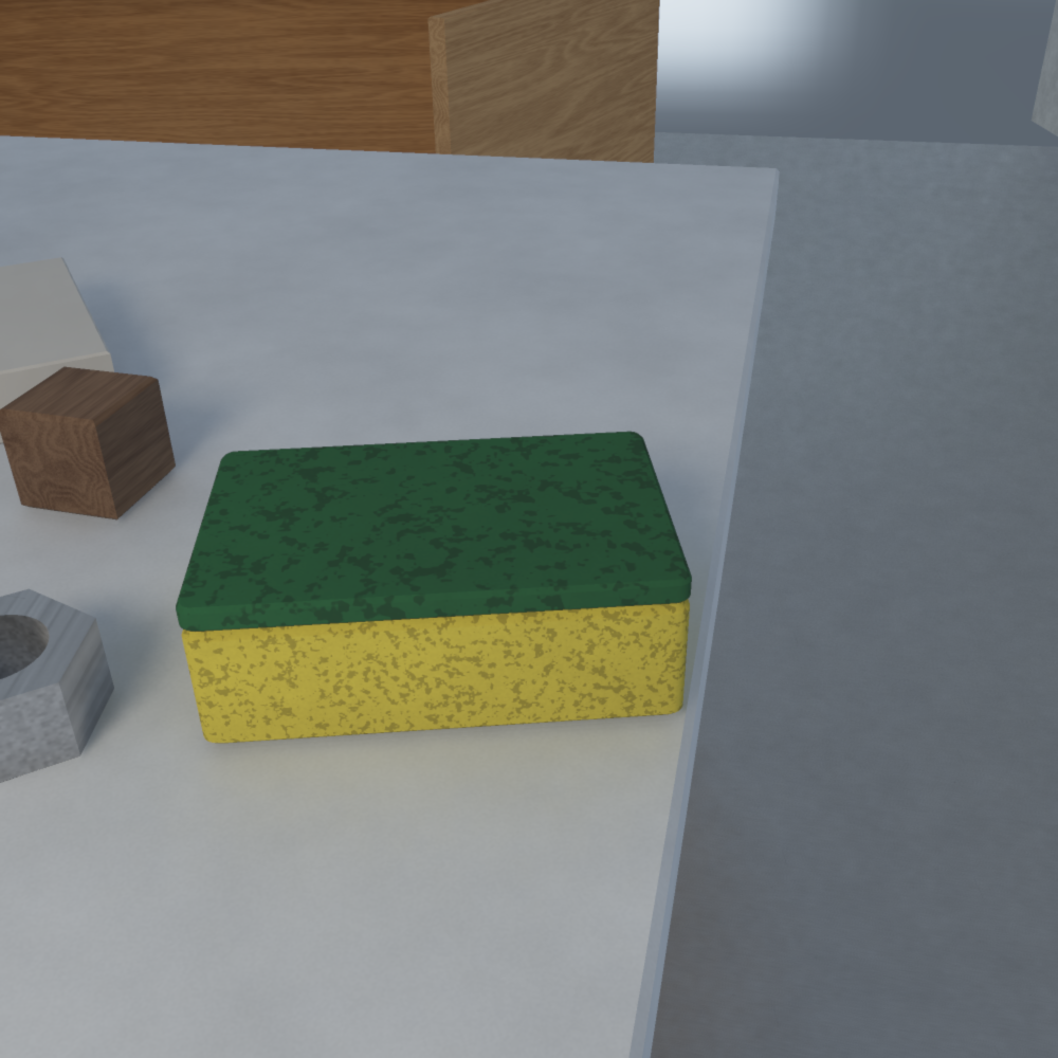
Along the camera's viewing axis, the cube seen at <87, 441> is 12.4 inches out.
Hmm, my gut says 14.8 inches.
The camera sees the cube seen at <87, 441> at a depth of 12.4 inches.
